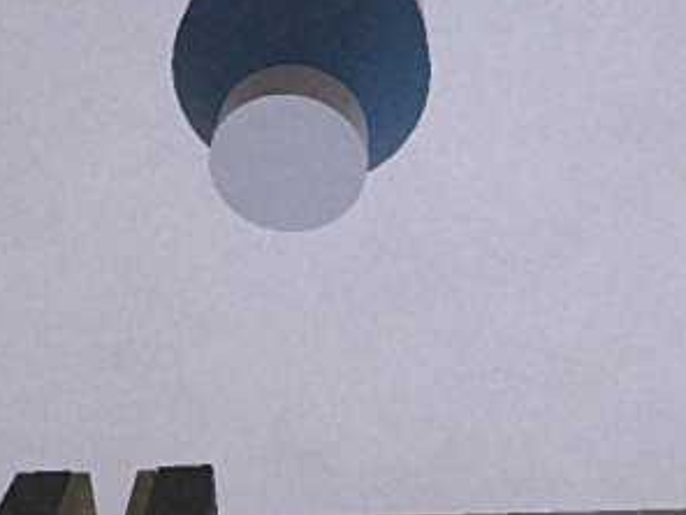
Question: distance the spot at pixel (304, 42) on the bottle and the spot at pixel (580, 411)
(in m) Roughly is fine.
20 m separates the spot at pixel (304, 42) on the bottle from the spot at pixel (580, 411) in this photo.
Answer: About 0.26 m, going by the photo. Is 20 m a typo?

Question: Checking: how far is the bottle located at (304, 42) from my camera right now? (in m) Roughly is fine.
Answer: Roughly 0.18 m

